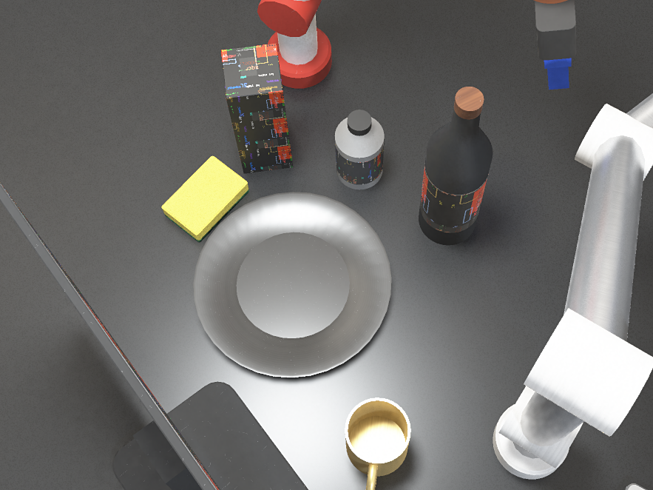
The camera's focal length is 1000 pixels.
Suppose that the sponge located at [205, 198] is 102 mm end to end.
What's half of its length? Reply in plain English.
It works out to 51 mm.
